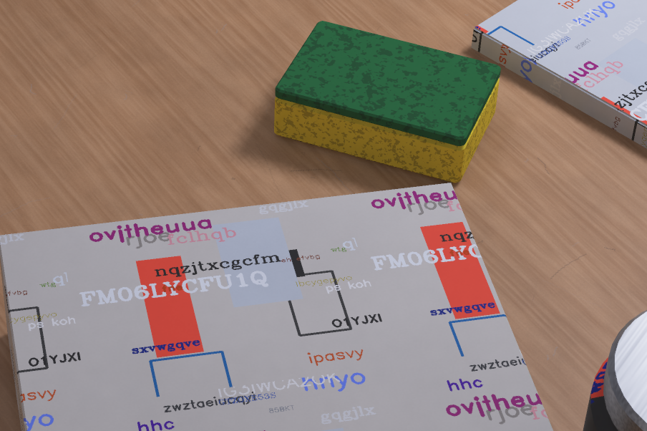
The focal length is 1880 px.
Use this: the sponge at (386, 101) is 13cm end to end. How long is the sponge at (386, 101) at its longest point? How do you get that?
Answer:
True size ≈ 13.0 cm (your figure)
So the length is 13.0 cm.
